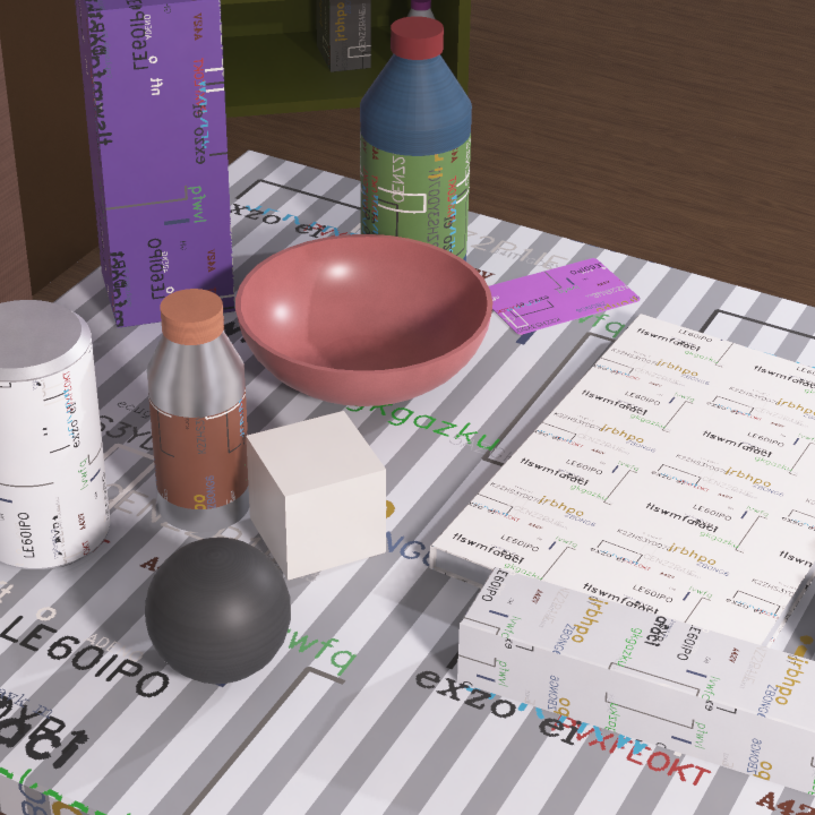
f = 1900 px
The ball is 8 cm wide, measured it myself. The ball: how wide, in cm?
8 cm
